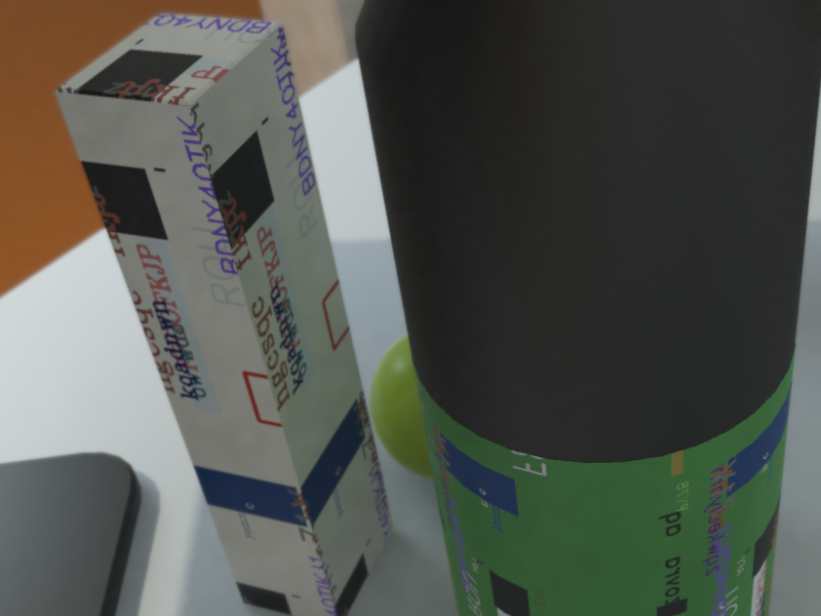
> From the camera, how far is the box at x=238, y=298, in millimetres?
Approximately 285 millimetres
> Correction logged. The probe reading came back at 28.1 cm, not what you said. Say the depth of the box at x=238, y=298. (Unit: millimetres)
281 millimetres
